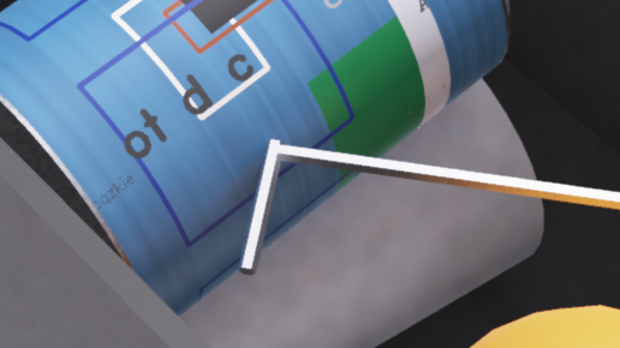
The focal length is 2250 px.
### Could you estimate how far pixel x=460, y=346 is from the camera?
~59 cm

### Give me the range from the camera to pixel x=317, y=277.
~52 cm

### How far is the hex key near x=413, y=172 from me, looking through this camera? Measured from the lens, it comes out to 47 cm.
47 cm

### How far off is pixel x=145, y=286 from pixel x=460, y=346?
~26 cm

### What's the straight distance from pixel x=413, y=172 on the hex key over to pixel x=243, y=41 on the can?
~5 cm

